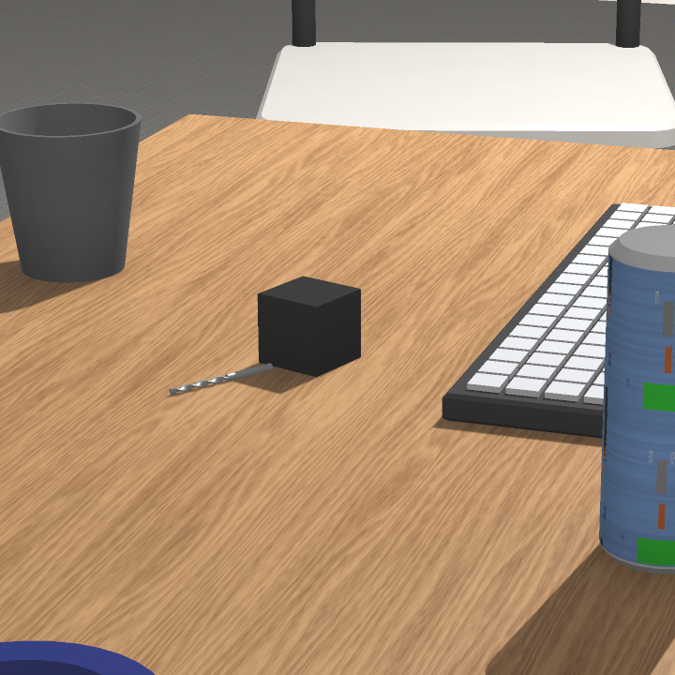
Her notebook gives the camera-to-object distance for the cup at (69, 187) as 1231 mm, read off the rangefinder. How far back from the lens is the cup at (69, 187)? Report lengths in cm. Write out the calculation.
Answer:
Distance ≈ 123.1 cm (given)
No estimate is needed, so the answer is 123.1 cm.
